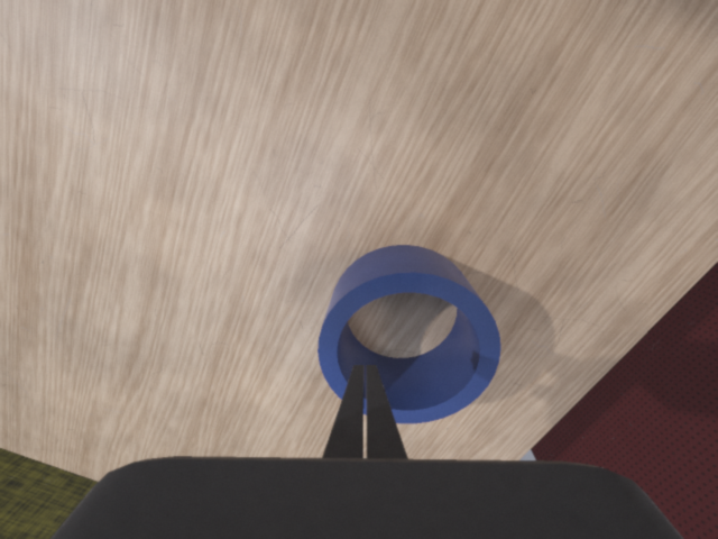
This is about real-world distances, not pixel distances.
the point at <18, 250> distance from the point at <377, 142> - 26 centimeters
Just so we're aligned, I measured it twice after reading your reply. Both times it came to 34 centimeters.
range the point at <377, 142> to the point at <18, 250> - 34 centimeters
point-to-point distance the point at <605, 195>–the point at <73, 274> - 46 centimeters
